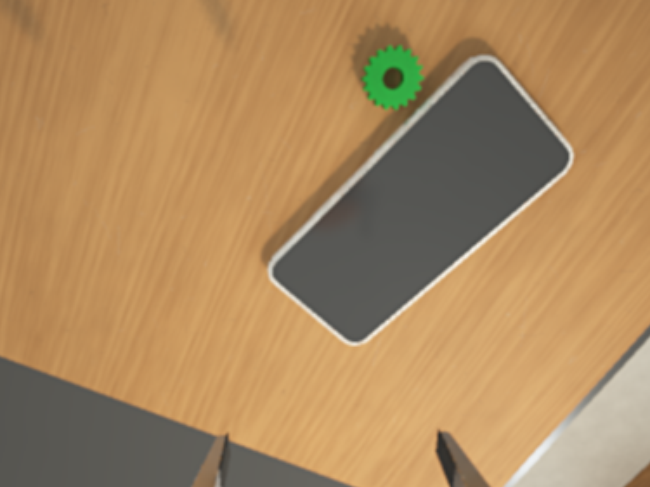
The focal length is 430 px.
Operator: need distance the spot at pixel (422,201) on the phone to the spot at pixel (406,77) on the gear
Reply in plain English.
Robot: My estimate is 6 centimeters.
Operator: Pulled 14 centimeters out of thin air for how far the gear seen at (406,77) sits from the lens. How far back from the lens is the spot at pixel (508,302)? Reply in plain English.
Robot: Estimated at 25.3 centimeters.
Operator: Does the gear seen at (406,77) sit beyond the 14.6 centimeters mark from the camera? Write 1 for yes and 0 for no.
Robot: 1
